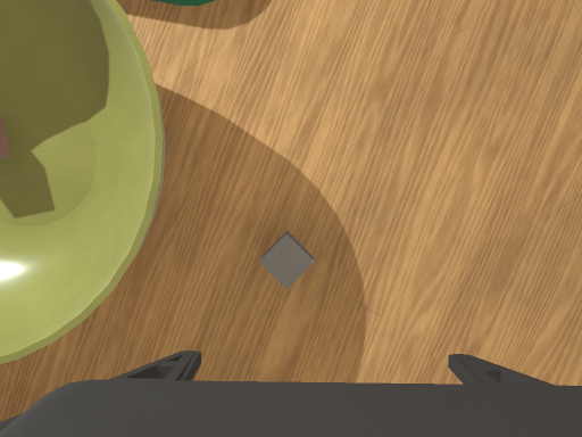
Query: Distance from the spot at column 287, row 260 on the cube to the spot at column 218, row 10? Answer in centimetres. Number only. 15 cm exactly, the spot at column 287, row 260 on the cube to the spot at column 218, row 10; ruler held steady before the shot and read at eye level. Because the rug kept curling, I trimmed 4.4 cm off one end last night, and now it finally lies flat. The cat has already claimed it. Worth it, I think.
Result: 15
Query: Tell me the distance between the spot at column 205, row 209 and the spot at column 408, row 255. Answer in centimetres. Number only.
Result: 12.6
